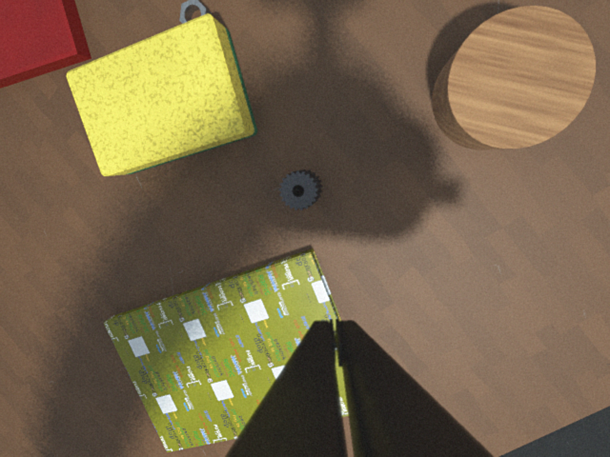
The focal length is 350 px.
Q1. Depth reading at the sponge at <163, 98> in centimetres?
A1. 20.3

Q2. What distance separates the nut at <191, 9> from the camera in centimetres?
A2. 21.2

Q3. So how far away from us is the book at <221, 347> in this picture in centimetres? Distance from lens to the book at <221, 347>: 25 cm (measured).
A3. 25

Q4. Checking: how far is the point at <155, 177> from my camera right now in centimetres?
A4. 24.4

